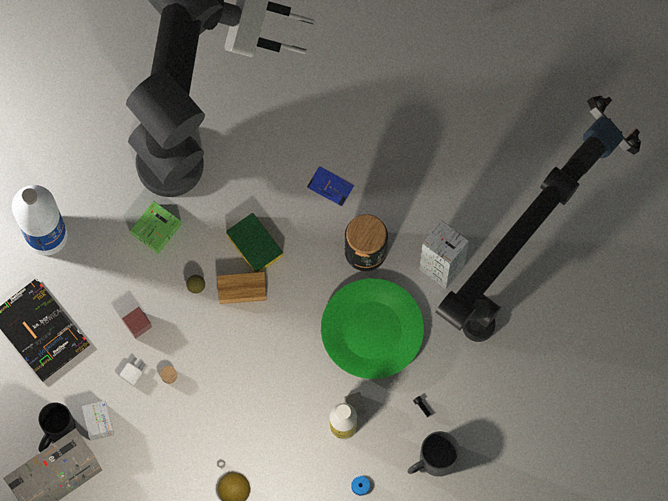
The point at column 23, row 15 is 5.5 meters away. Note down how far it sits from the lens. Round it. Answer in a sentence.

The camera is separated from the point at column 23, row 15 by 5.5 meters.

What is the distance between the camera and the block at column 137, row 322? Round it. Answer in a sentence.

The range from the camera to the block at column 137, row 322 is 5.3 meters.

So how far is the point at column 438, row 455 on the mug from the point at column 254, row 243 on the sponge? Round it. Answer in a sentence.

In the real scene, the point at column 438, row 455 on the mug and the point at column 254, row 243 on the sponge are separated by 0.6 meters, point to point.

